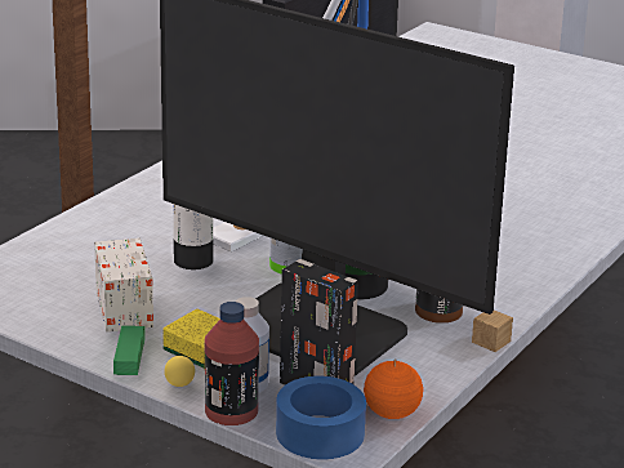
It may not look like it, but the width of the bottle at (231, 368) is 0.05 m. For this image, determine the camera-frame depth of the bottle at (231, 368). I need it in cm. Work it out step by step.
Real span: about 5.0 cm (your figure)
Edge pixels: (205, 363), (258, 363)
Span in pixels = 258 - 205 = 53 px
Focal length: about 1470 px
Depth = focal length * real span / span in pixels = 1470 * 5.0 / 53 = 138.7 cm
